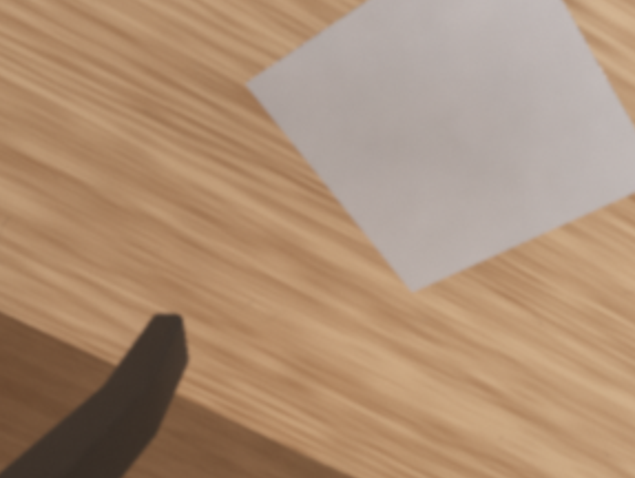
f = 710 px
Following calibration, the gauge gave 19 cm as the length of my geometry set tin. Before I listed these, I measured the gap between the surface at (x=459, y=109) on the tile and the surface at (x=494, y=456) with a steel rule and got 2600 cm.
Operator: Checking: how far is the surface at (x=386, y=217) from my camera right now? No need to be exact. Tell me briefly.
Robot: 26 cm.
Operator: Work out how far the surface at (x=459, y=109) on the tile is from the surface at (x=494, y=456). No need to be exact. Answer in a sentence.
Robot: 2600 cm can't be right. It looks like about 18 cm.
